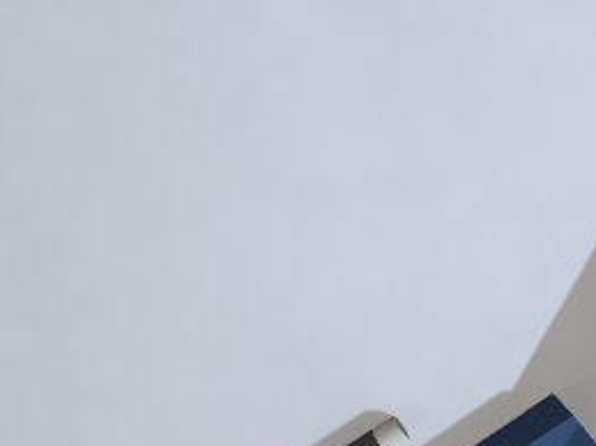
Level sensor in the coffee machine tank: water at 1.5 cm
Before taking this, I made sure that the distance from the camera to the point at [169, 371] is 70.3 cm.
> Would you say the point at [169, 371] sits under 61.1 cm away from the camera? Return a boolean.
false
